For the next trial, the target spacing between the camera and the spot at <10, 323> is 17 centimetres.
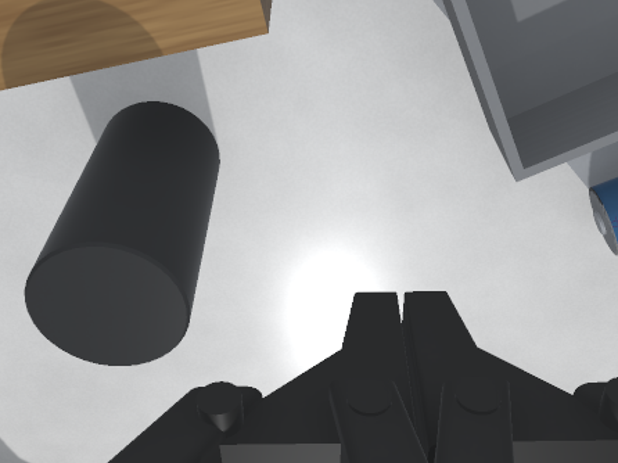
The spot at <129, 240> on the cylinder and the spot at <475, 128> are 10 centimetres apart.
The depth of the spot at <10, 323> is 23 centimetres.
